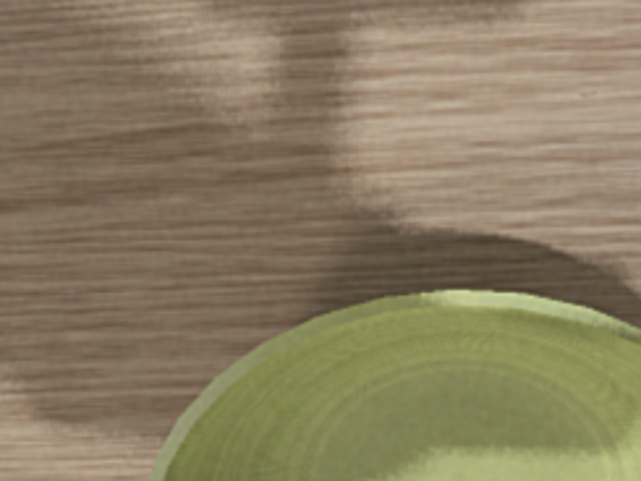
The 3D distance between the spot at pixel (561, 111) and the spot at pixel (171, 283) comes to 0.104 m.
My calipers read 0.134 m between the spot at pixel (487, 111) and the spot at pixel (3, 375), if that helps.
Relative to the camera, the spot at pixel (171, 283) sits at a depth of 0.153 m.
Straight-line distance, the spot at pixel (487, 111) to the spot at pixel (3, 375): 0.134 m.
